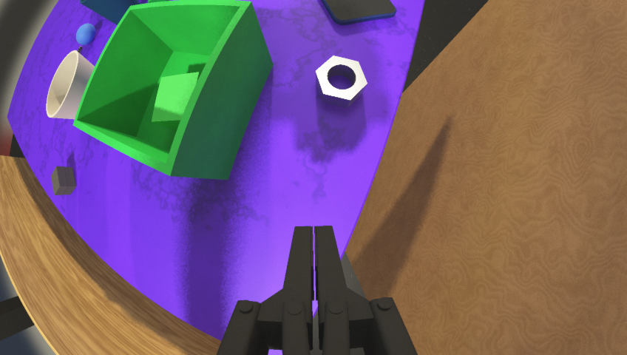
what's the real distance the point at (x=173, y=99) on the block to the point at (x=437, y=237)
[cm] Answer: 38.8 cm
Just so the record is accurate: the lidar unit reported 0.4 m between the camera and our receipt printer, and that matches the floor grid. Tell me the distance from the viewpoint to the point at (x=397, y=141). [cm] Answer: 74.7 cm
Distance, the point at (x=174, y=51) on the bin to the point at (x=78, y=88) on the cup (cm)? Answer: 12 cm
